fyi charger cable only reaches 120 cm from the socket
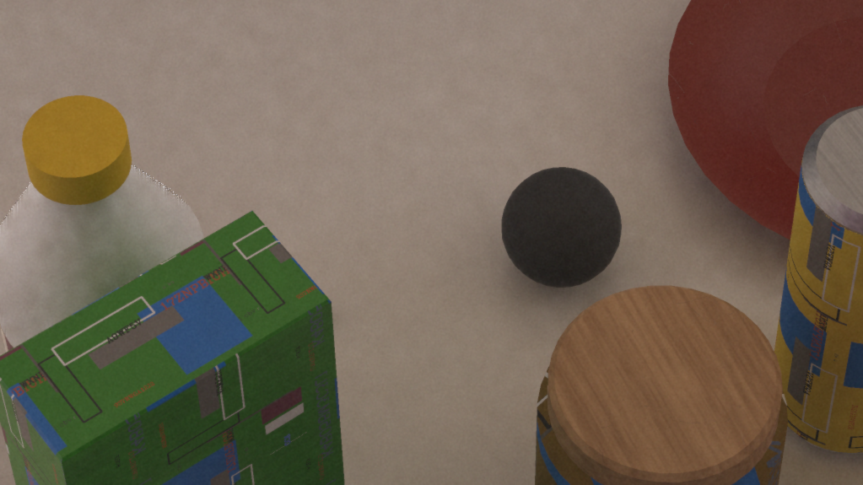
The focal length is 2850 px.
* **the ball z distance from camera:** 99 cm.
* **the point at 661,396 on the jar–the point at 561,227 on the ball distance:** 12 cm.
